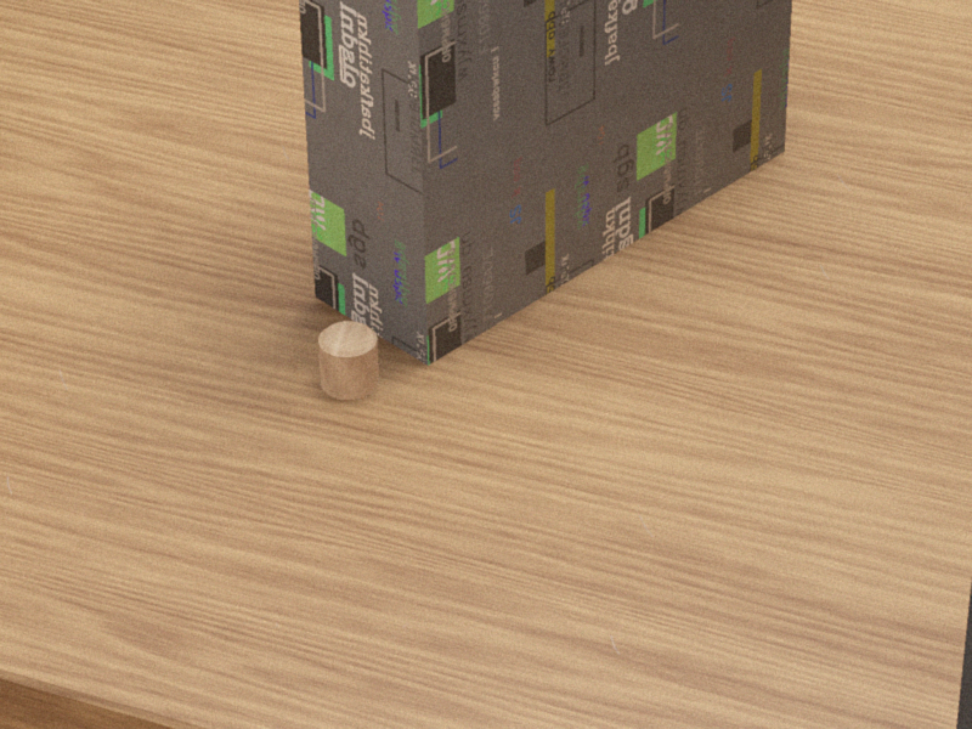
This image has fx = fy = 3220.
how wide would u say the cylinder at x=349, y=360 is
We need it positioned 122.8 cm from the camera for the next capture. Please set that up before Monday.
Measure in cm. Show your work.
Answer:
Depth: about 113.6 cm
Edges: (320, 362), (377, 359)
Size in pixels = sqrt((377 - 320)^2 + (362 - 359)^2) = 57 px
Real size = depth * size in pixels / focal length = 113.6 * 57 / 3220 = 2.0 cm
